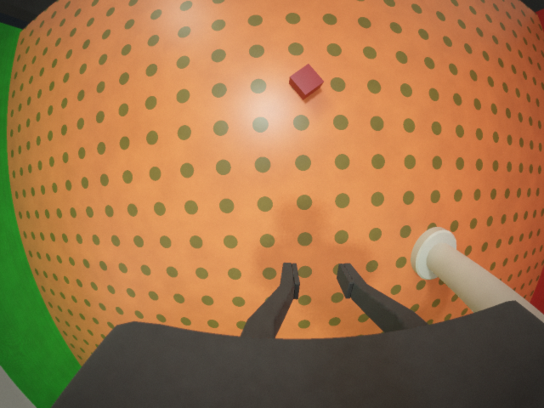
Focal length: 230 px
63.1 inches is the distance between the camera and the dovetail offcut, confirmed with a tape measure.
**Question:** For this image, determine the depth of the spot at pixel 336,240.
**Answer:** ~12.8 inches.

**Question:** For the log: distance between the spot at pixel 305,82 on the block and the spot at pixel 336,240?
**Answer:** ~8.6 inches.

